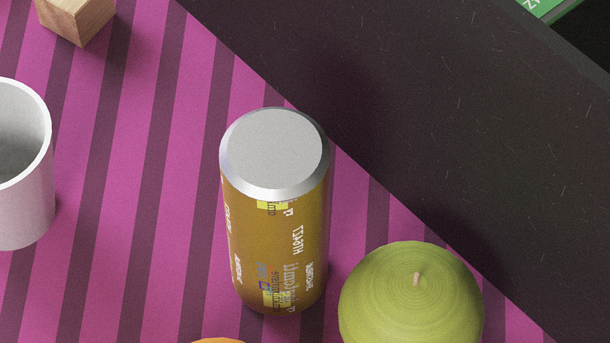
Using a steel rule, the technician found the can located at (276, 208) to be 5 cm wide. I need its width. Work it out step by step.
Physical span ≈ 5.0 cm (as stated)
So the width is 5.0 cm.
